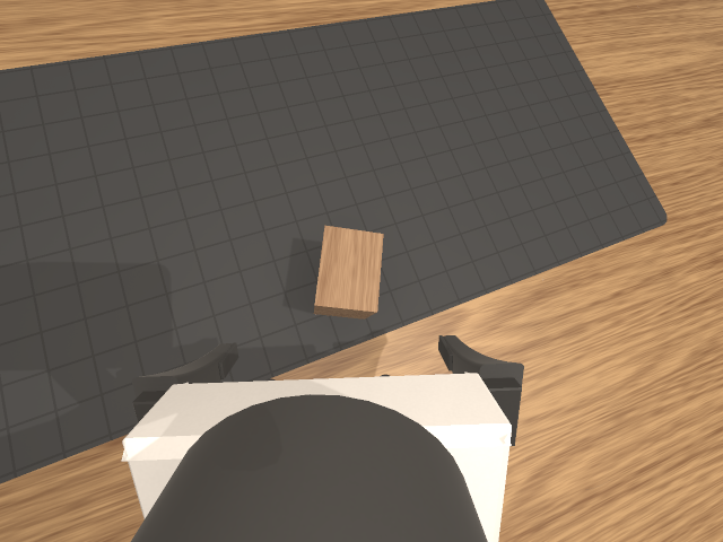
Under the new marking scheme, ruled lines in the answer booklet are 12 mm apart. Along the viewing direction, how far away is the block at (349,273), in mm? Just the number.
155
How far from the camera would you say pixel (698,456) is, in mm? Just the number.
205
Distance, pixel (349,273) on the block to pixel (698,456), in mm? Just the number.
259
